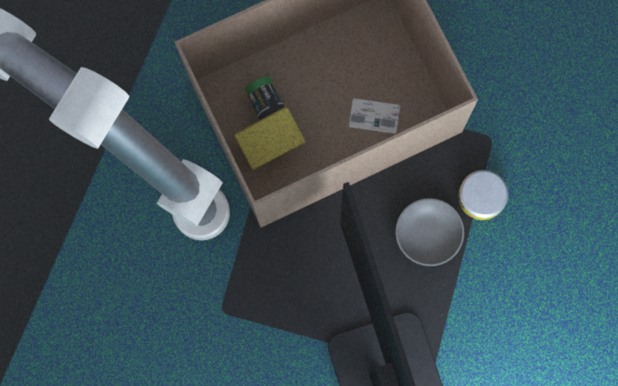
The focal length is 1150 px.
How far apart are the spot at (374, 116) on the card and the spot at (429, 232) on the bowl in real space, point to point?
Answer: 0.8 ft
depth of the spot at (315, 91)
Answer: 6.8 ft
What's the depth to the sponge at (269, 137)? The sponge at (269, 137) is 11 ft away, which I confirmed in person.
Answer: 11 ft
